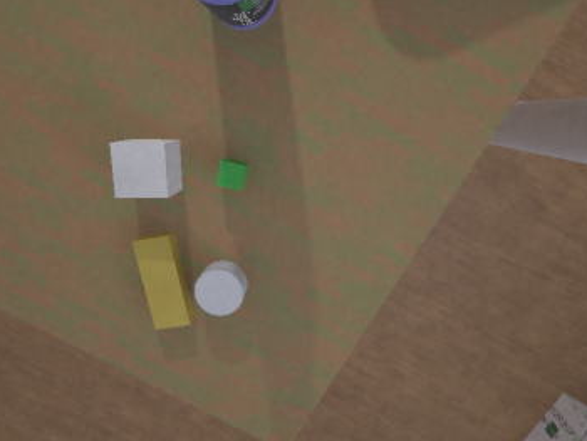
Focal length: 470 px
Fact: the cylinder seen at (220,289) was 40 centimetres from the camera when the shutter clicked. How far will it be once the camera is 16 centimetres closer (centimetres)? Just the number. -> 24
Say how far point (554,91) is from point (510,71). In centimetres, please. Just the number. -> 103.4
